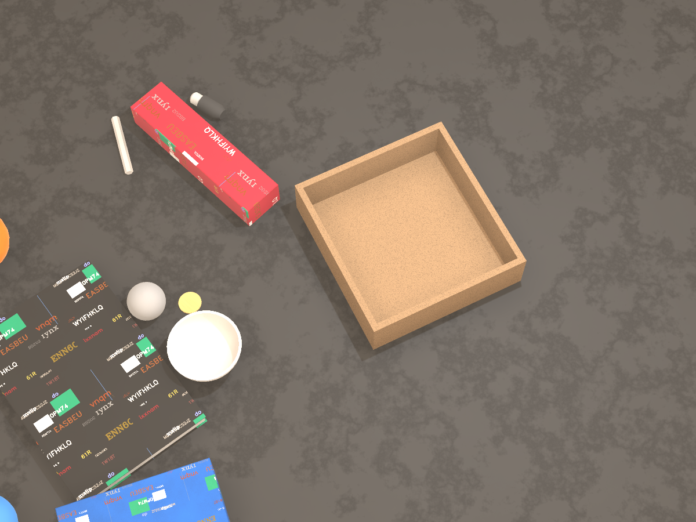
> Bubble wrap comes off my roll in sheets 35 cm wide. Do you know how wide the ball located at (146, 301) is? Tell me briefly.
About 4 cm across.
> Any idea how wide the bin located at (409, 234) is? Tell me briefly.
Just about 19 cm.
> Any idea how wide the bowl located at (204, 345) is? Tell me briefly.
I'd estimate 8 cm.
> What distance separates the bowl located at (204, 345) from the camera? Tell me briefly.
Close to 139 cm.
